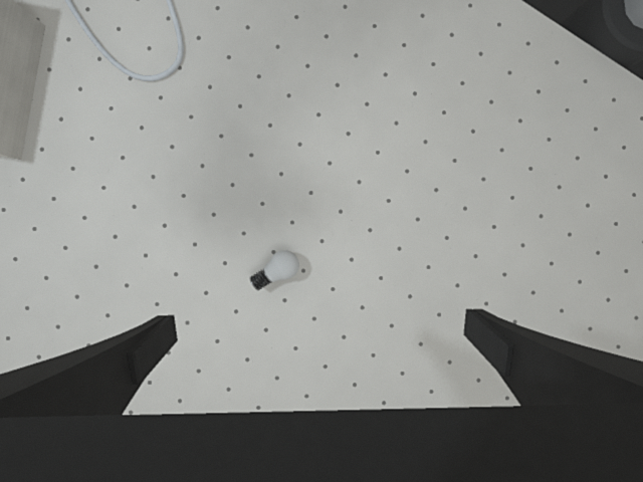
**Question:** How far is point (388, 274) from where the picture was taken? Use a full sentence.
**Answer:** Point (388, 274) sits 11.8 in from the camera.

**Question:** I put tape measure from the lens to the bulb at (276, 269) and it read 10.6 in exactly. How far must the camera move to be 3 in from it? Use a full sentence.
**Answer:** That comes to 7.6 in.

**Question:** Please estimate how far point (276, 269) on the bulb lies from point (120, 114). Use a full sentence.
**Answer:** A string stretched from point (276, 269) on the bulb to point (120, 114) would measure 8.9 in.

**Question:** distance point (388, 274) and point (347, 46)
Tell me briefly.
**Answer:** Straight-line distance, point (388, 274) to point (347, 46): 9.4 in.

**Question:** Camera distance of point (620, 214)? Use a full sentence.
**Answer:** The range from the camera to point (620, 214) is 11.9 in.

